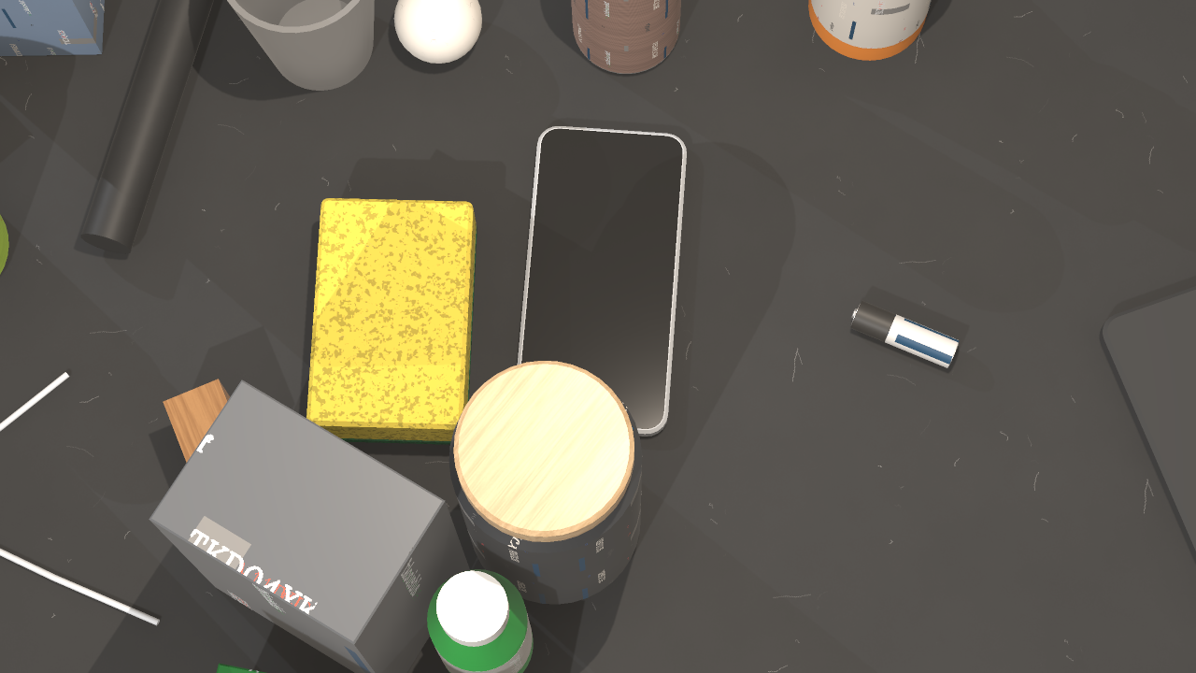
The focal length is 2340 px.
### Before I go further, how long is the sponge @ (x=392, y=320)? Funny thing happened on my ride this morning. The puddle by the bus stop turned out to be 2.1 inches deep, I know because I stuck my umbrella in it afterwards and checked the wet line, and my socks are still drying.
4.5 inches

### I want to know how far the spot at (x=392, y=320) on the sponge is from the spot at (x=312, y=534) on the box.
7 inches

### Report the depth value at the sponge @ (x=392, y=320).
42.7 inches

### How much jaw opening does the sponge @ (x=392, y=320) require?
2.9 inches

